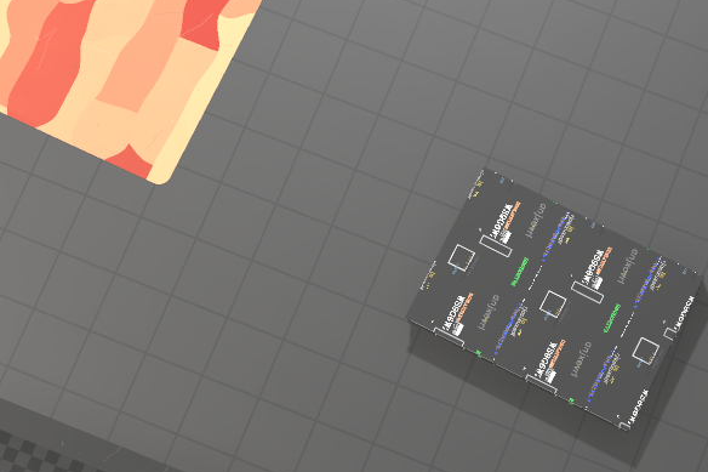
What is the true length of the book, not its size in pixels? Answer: 0.2 metres.
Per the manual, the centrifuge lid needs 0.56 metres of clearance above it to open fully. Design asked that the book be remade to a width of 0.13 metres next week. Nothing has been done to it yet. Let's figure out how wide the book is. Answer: 0.14 metres.
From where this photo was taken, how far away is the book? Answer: 1.85 metres.
